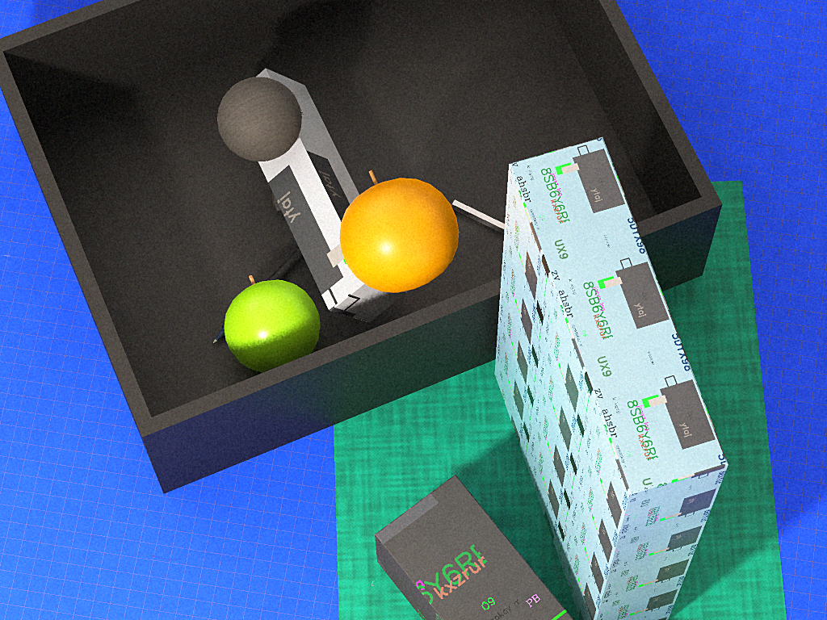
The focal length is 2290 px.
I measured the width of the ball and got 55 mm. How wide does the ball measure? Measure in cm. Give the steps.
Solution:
Physical size = 5.5 cm (as stated)
Answer: 5.5 cm
